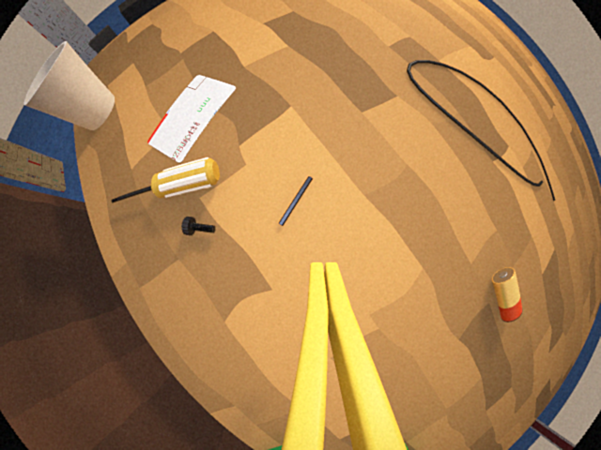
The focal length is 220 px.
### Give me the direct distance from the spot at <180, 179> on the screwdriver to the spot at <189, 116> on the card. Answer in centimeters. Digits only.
7.2

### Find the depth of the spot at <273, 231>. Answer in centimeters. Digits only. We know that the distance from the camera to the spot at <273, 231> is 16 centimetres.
16

